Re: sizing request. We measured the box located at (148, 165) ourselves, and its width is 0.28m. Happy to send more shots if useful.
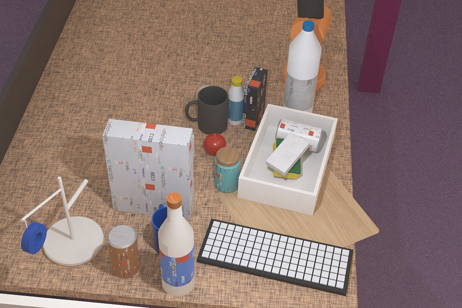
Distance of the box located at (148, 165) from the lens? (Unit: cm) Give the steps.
Real size ≈ 28.0 cm, as given
Opposite edges: (106, 164), (193, 174)
Apparent size = √((193 − 106)² + (174 − 164)²) = 88 px
Focal length ≈ 680 px
Depth = focal length × real size / apparent size = 680 × 28.0 / 88 = 216.4 cm
